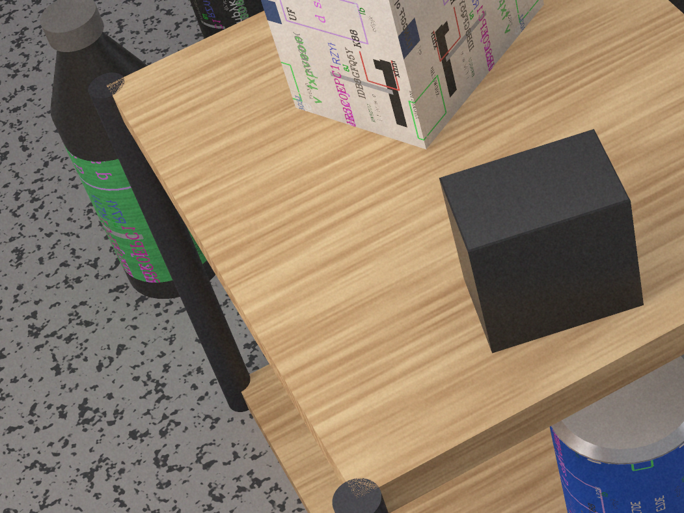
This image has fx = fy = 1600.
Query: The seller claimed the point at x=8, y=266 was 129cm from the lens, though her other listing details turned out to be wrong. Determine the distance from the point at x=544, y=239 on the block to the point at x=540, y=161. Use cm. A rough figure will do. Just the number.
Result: 3
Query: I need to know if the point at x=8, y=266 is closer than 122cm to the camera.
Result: yes
